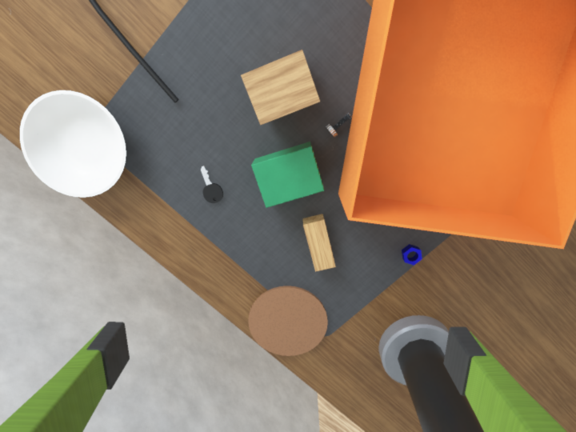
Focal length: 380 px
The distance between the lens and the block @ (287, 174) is 38 centimeters.
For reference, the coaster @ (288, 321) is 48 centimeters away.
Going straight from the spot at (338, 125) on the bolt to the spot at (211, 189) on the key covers 15 centimeters.
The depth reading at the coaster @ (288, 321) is 48 centimeters.
